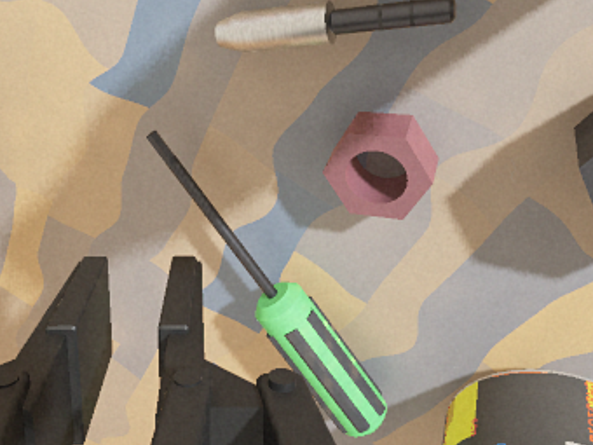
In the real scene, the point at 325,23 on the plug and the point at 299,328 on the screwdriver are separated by 0.102 m, point to point.
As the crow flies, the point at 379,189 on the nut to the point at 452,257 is 0.034 m.
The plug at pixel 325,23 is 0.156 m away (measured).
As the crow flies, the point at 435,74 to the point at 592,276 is 0.075 m.
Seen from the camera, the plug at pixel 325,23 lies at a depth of 0.156 m.
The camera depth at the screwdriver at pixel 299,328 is 0.214 m.
